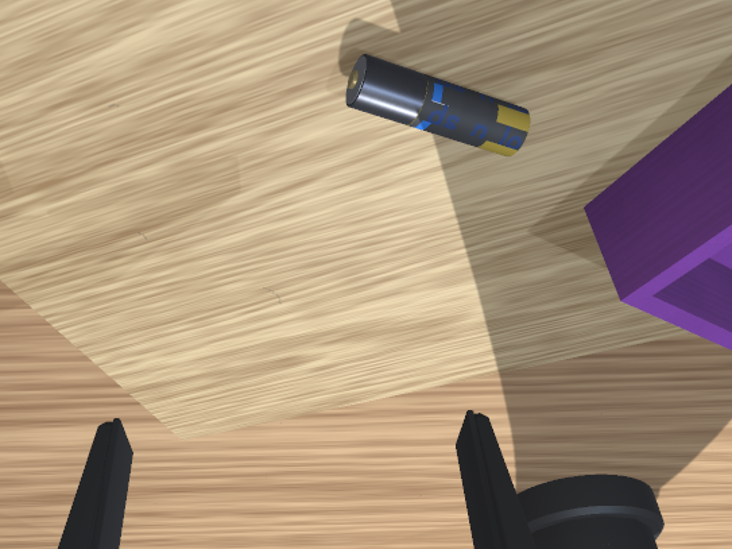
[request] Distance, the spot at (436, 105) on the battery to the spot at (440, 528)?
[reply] It comes to 33.8cm.
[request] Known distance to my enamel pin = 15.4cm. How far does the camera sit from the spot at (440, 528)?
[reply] Depth: 45.3cm.
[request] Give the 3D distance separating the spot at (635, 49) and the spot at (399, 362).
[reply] Around 15.7cm, point to point.
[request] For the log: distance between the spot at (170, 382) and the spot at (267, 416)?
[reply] Close to 5.2cm.
